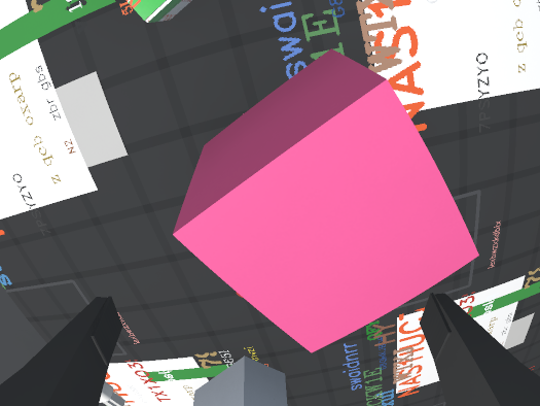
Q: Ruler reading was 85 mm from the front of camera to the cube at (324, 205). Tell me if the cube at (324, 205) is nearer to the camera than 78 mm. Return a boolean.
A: false
